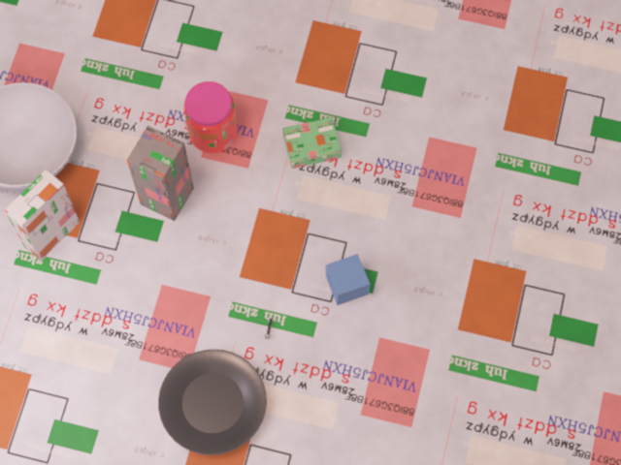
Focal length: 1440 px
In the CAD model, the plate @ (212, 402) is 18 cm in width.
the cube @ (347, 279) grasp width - 6 cm
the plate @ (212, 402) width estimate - 18 cm
